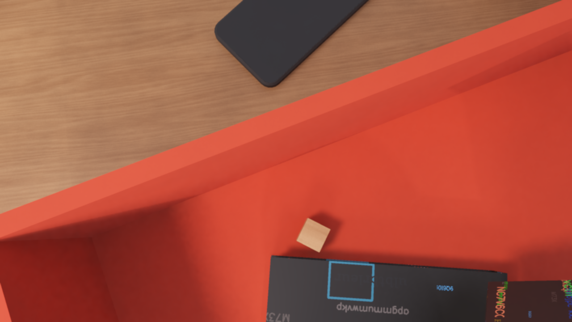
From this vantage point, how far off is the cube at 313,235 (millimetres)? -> approximately 312 mm
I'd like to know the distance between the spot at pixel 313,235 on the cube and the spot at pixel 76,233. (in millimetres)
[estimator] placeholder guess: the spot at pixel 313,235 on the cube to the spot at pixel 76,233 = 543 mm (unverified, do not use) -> approximately 157 mm
